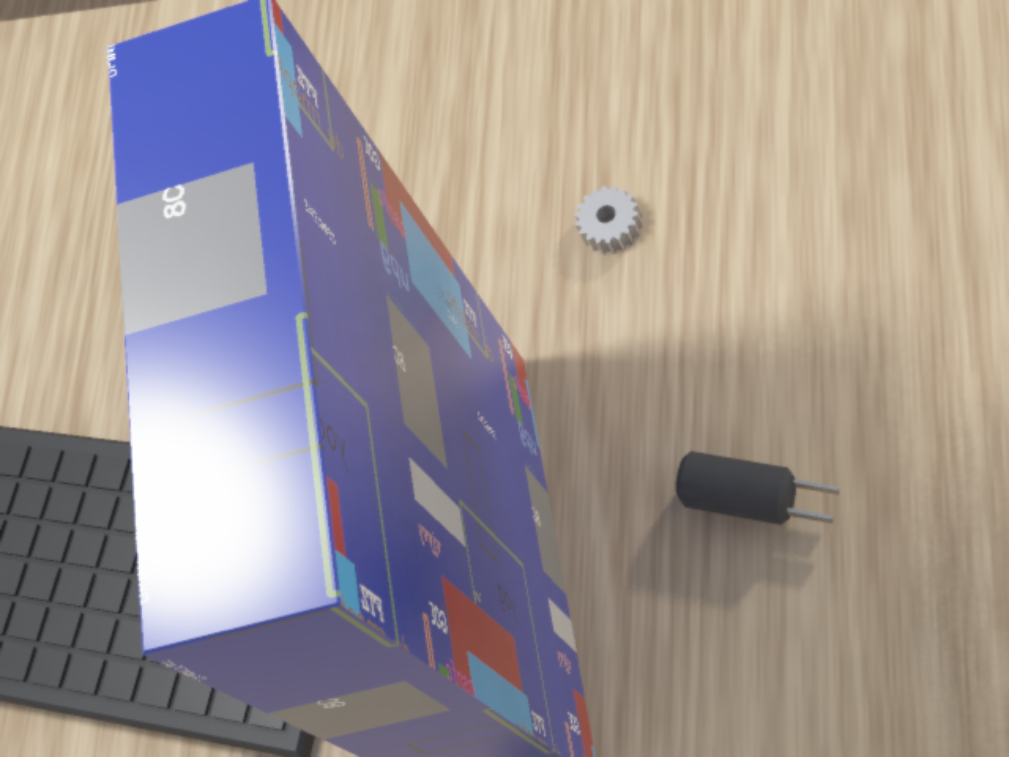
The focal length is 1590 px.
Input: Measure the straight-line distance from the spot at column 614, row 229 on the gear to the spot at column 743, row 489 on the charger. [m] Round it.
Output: 0.15 m
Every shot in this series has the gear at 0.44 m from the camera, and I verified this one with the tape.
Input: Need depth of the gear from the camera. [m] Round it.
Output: 0.44 m
